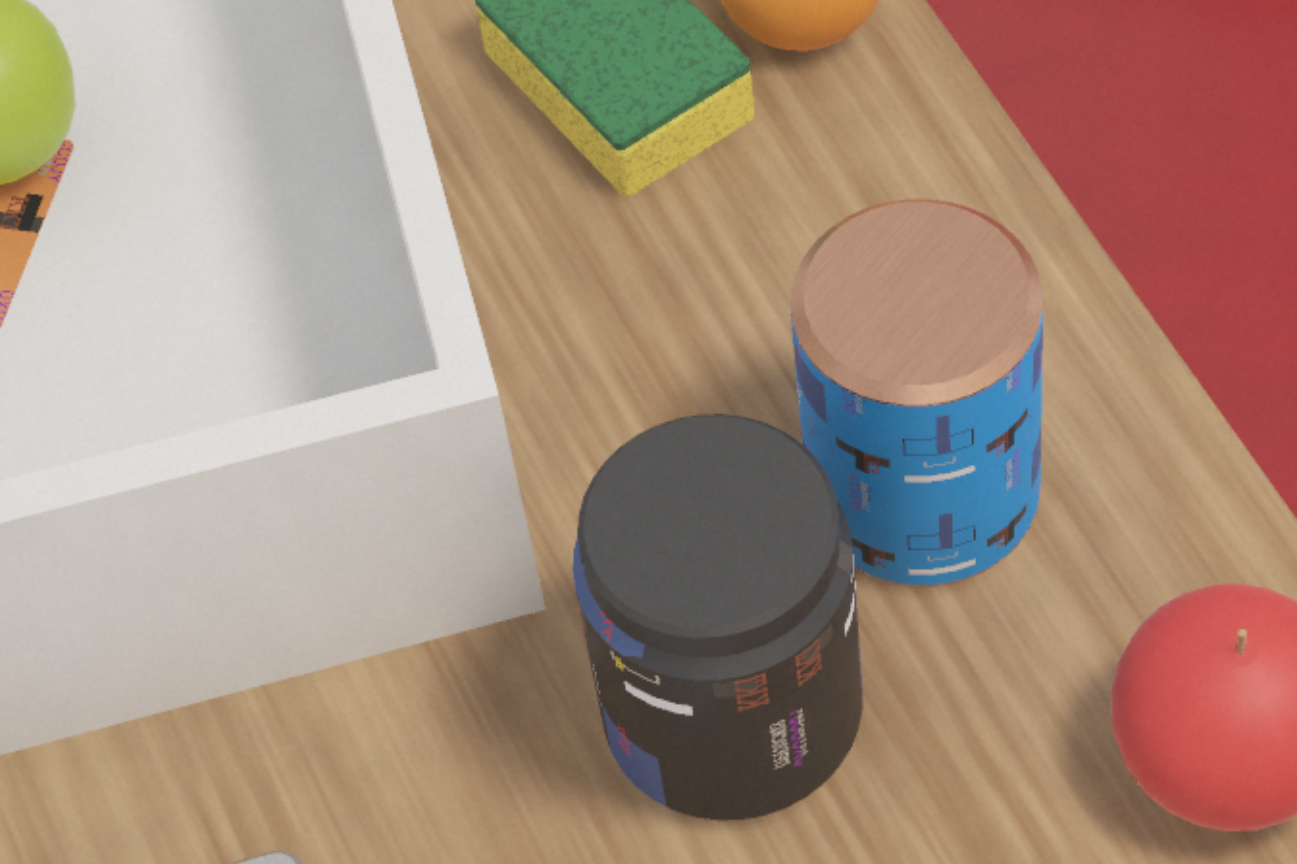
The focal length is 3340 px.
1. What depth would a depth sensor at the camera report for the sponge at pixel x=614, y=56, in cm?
Approximately 113 centimetres.
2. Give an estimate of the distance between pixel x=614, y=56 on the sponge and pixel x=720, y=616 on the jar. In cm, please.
Approximately 28 centimetres.
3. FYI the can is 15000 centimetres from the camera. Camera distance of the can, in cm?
Roughly 95.4 centimetres. The 15000 centimetres figure must have the wrong number or unit.
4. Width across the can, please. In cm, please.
Approximately 7.1 centimetres.
